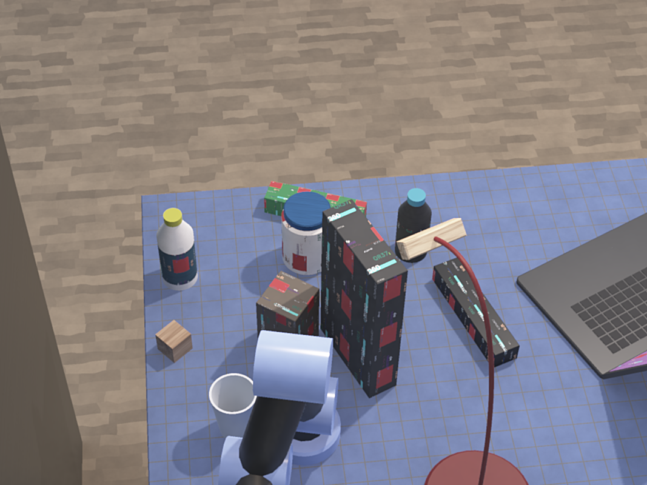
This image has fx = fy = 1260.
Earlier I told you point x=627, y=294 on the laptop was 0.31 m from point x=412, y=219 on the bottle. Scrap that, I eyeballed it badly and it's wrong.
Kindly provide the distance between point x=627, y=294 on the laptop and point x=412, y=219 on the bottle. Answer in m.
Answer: Roughly 0.39 m.
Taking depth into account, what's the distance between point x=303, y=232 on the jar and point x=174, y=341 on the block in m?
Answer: Roughly 0.28 m.
